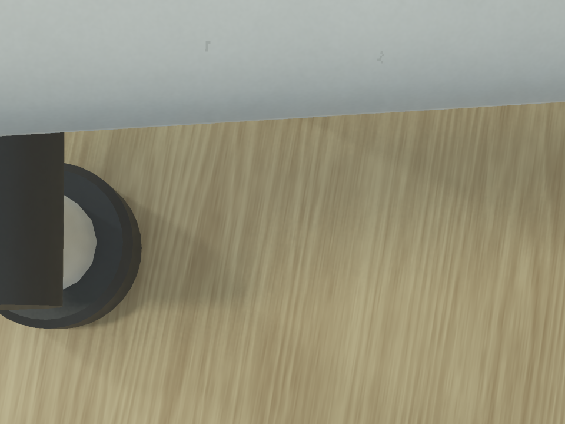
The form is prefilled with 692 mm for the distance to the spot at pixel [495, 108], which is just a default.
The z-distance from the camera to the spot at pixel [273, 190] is 457 mm.
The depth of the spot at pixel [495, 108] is 463 mm.
